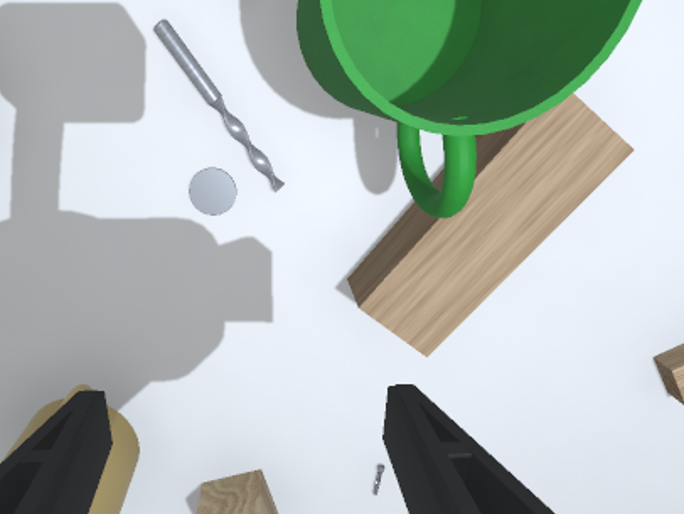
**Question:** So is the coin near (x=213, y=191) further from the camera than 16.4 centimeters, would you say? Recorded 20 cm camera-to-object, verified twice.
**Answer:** Yes

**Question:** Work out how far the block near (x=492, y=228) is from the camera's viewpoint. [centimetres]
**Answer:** 19.1

